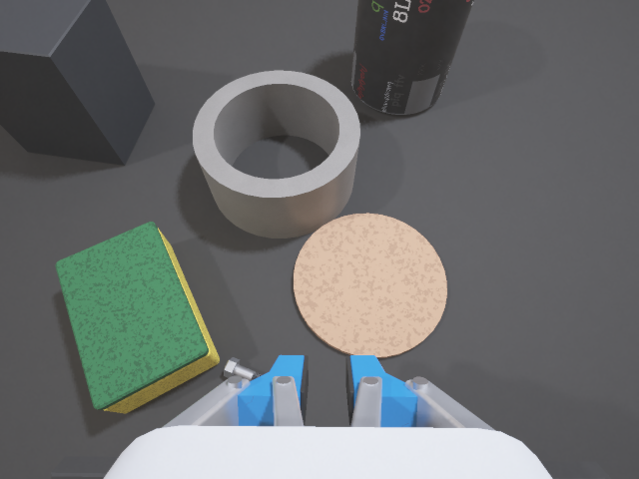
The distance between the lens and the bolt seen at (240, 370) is 0.21 m.
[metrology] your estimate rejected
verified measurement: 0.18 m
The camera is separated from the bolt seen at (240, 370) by 0.18 m.
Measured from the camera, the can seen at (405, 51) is 0.22 m away.
